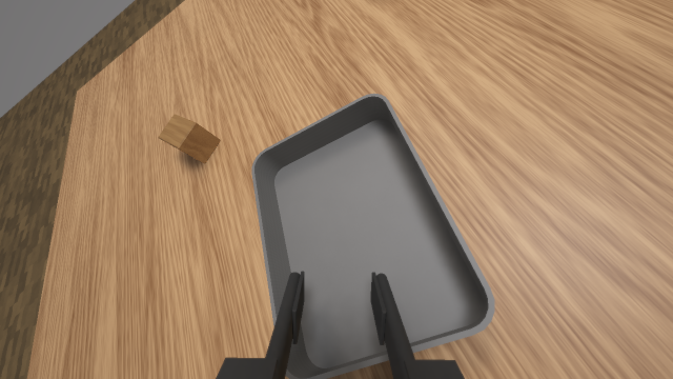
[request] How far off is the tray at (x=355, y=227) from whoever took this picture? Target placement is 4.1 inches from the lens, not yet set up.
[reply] 6.2 inches.
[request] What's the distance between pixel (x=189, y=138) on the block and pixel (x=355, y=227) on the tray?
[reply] 6.3 inches.
